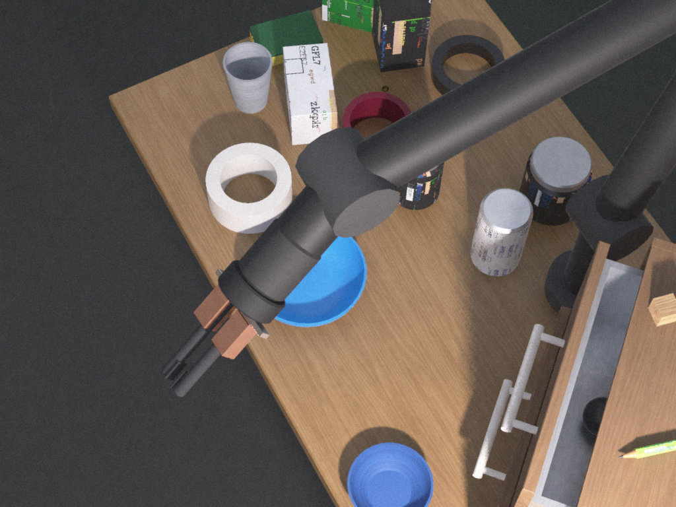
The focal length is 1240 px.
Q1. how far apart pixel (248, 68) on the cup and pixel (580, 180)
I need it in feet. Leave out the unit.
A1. 1.6

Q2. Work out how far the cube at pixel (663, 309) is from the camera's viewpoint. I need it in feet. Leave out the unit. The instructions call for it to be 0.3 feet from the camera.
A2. 4

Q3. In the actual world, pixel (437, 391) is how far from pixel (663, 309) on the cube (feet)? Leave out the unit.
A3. 1.3

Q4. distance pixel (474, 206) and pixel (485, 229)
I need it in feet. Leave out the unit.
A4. 0.5

